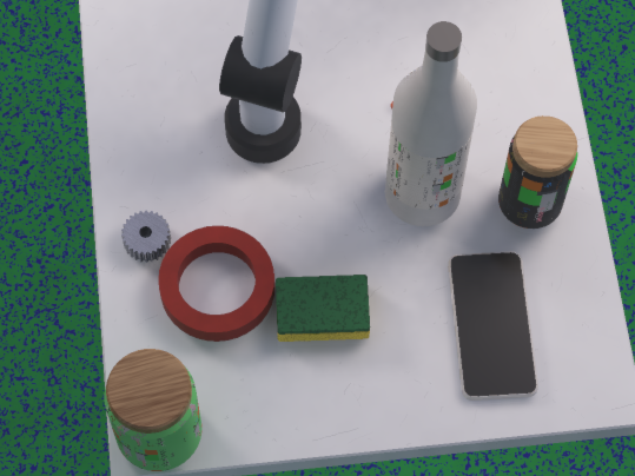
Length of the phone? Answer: 0.15 m
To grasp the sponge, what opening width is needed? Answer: 0.06 m
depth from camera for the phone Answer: 1.69 m
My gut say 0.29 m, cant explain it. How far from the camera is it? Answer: 1.69 m
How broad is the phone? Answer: 0.07 m
